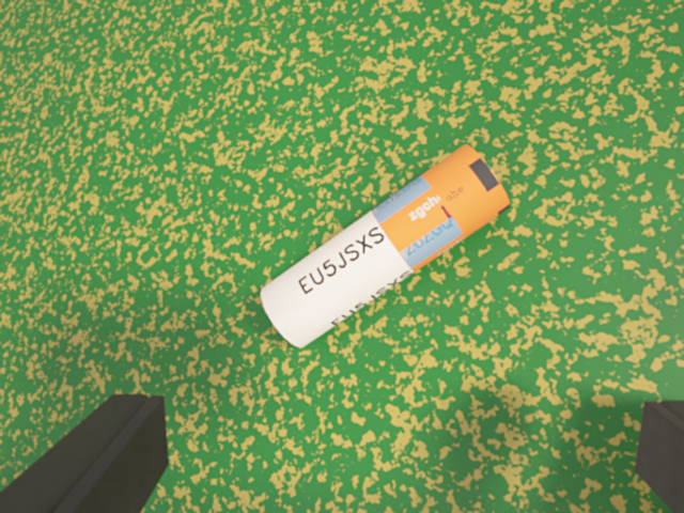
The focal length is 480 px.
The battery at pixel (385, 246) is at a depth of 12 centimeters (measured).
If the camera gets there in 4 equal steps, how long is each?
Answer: It works out to 3 centimeters.
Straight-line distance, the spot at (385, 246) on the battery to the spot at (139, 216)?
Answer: I get 10.5 centimeters.
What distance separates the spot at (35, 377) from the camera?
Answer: Depth: 17.7 centimeters.
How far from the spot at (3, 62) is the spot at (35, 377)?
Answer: I get 15.9 centimeters.
